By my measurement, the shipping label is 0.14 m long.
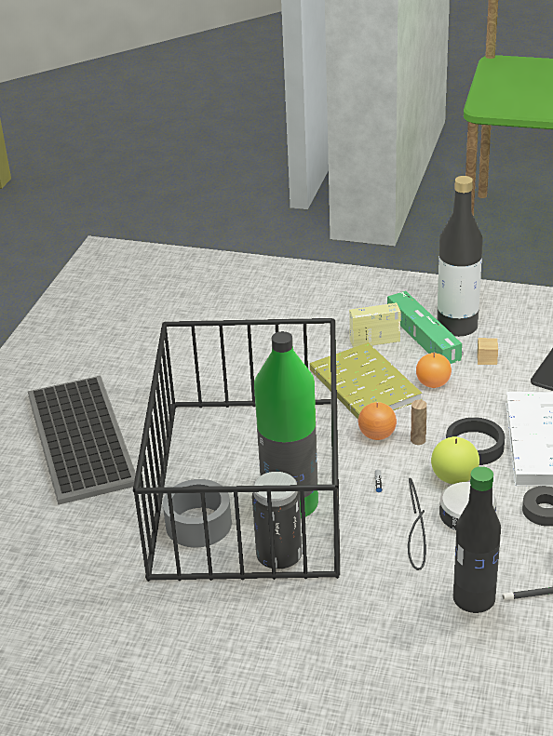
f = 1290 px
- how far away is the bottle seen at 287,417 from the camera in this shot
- 1.9 m
